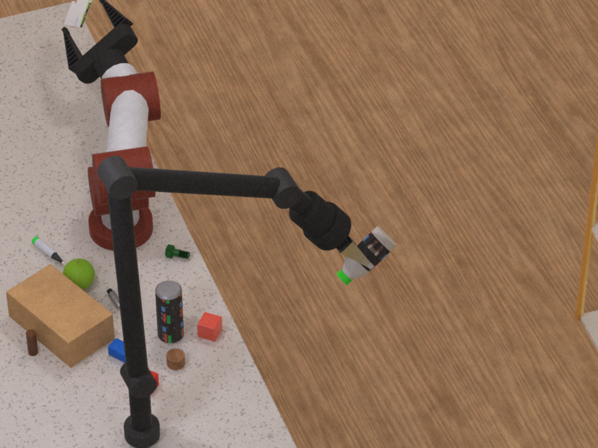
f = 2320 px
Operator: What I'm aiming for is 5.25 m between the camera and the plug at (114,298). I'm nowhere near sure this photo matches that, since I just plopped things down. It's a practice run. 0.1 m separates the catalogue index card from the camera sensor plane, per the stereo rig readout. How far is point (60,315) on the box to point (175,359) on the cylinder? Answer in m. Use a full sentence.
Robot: In the real scene, point (60,315) on the box and point (175,359) on the cylinder are separated by 0.25 m, point to point.
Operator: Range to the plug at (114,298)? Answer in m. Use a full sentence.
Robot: The plug at (114,298) has a depth from the camera of 4.72 m.
